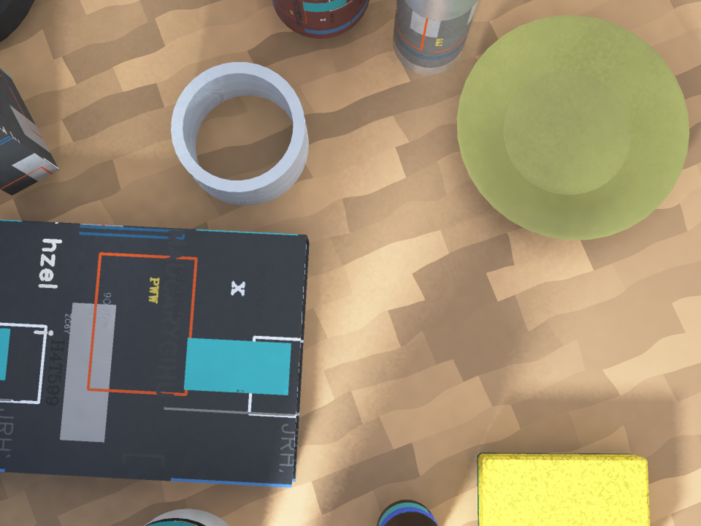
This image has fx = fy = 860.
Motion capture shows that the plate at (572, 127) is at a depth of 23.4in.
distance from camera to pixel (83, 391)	21.5in
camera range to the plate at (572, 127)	23.4in
